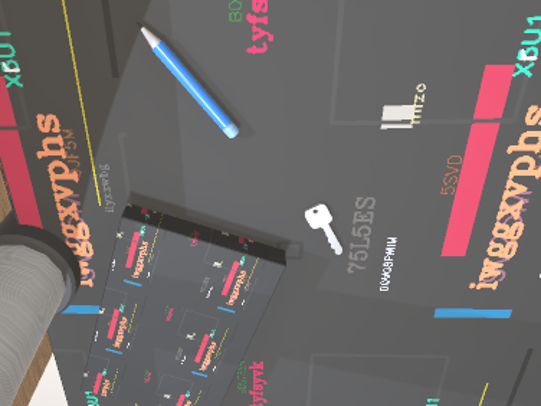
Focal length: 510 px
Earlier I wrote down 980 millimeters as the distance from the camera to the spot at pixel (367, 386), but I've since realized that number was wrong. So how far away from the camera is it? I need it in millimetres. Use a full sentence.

The camera sees the spot at pixel (367, 386) at a depth of 512 millimeters.

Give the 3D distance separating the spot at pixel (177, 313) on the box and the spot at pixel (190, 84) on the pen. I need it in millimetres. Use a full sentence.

The 3D distance between the spot at pixel (177, 313) on the box and the spot at pixel (190, 84) on the pen comes to 193 millimeters.

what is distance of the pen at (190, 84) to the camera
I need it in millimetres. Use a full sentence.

The range from the camera to the pen at (190, 84) is 361 millimeters.

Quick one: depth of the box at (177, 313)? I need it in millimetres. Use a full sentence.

The box at (177, 313) sits 434 millimeters from the camera.

